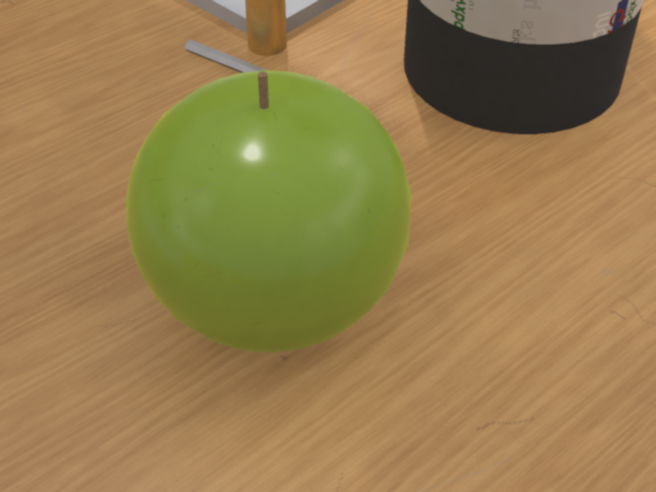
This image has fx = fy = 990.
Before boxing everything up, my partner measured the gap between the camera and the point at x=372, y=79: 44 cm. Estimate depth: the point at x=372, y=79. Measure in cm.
44
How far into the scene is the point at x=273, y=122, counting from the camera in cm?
28.4
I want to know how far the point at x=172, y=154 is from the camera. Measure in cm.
28.6
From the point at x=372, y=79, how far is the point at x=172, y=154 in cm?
17.3
